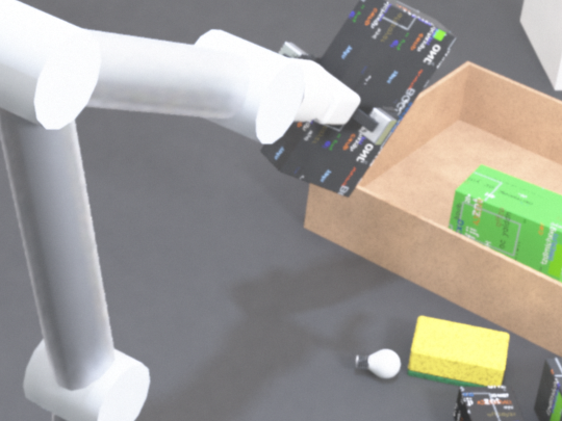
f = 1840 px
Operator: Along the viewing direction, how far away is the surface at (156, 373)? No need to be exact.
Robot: 5 feet.
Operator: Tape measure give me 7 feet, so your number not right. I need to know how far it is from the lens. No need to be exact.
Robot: 7 feet.
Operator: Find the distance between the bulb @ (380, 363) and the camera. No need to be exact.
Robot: 7 feet.
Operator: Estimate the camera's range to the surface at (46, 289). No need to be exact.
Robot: 5 feet.
